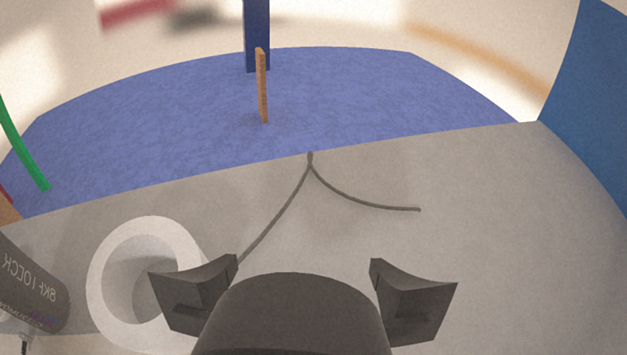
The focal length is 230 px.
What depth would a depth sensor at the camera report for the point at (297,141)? About 1774 mm
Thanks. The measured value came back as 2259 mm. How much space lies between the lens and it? 2259 mm
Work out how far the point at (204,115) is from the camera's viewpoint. About 2561 mm
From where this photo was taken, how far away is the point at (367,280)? About 245 mm
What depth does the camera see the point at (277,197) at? About 325 mm
